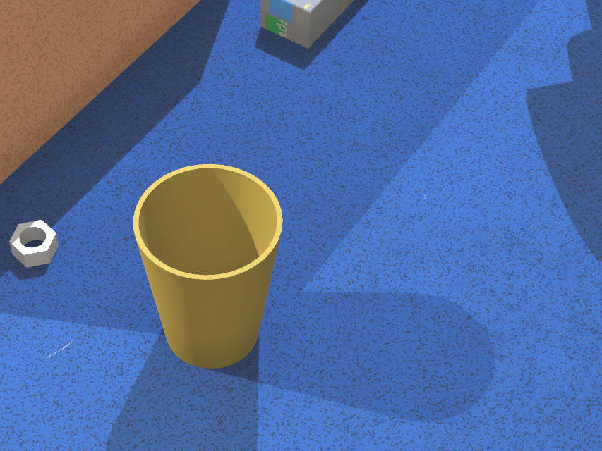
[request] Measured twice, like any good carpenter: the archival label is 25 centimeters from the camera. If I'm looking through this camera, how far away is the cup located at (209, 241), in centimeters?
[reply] 76
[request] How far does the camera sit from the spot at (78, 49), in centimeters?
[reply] 86
